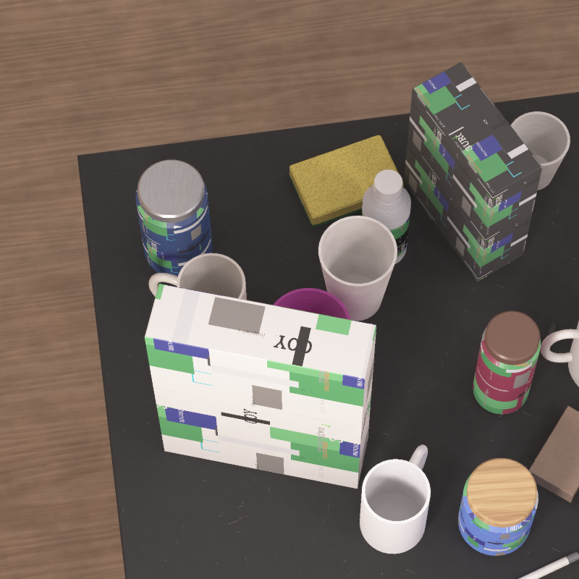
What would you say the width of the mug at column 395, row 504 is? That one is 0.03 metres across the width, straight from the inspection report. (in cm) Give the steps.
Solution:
Physical size ≈ 3.0 cm (from the question)
There's nothing to calculate: the width is 3.0 cm.
